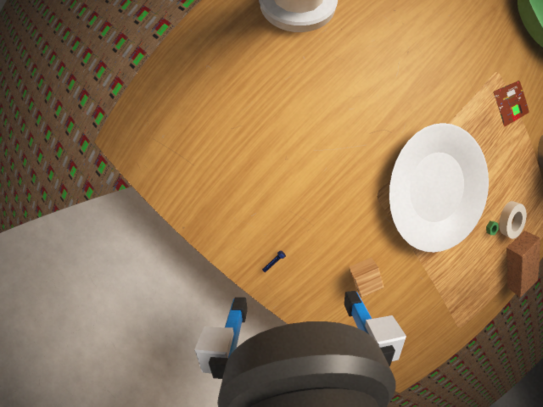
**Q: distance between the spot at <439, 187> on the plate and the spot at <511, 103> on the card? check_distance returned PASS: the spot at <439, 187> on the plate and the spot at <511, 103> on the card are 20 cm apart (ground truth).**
20 cm

